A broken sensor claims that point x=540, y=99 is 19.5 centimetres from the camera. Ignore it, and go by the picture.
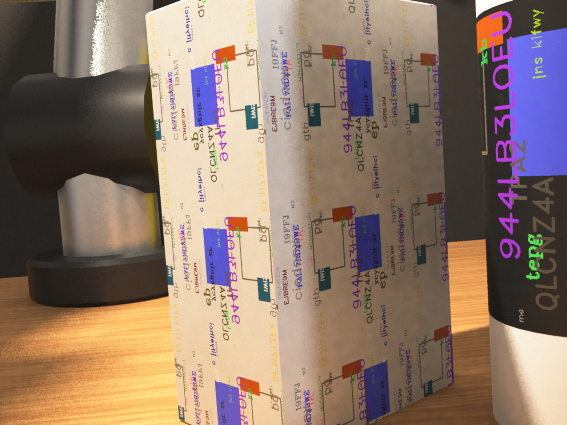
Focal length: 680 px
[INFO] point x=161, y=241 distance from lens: 60.2 centimetres
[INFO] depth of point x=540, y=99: 21.6 centimetres
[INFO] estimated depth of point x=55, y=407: 30 centimetres
